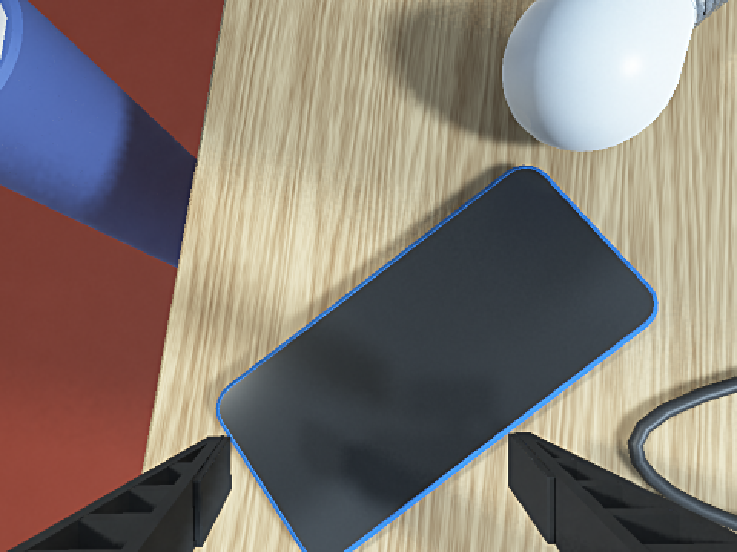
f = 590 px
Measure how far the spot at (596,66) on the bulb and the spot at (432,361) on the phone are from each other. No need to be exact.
4 inches
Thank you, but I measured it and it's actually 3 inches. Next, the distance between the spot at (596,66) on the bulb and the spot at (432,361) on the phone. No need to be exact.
3 inches
